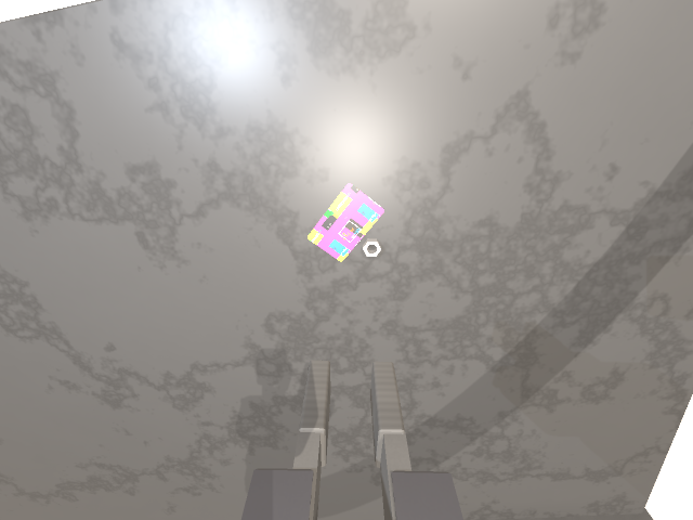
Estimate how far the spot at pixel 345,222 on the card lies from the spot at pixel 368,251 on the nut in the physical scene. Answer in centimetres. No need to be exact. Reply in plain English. 5 cm
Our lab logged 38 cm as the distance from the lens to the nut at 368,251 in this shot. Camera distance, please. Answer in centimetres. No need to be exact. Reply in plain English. Depth: 38 cm.
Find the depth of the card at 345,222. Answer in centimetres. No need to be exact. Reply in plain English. It's 37 cm away.
